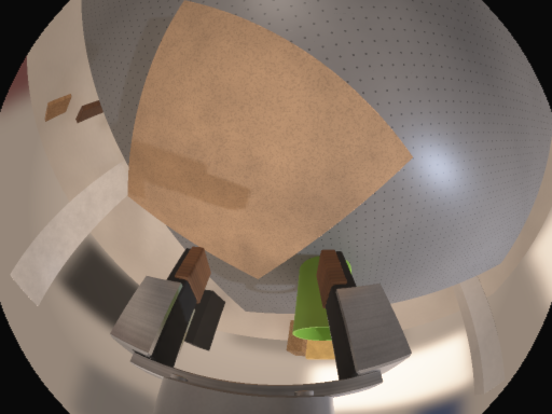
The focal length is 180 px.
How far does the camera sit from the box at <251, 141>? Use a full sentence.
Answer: Along the camera's viewing axis, the box at <251, 141> is 4.5 in out.
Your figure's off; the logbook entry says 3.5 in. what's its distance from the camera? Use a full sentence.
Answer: The range from the camera to the box at <251, 141> is 3.5 in.
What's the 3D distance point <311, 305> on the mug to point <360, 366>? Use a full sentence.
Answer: Measured point to point, point <311, 305> on the mug and point <360, 366> are 5.1 in apart.
